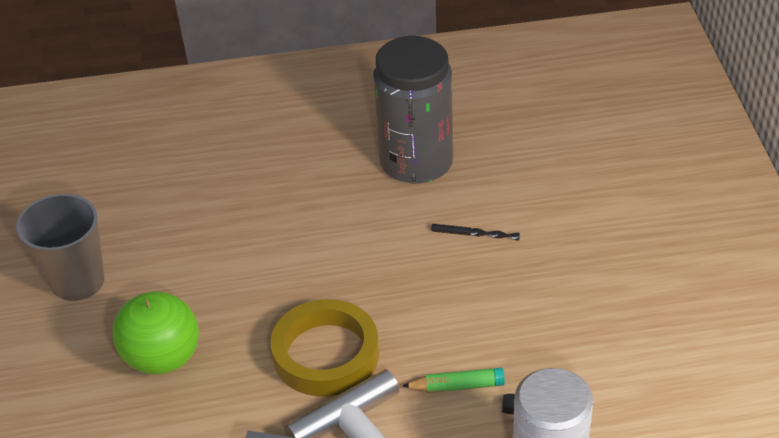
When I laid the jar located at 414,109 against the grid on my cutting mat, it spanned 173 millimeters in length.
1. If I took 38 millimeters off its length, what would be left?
135 millimeters
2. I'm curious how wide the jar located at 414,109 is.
88 millimeters
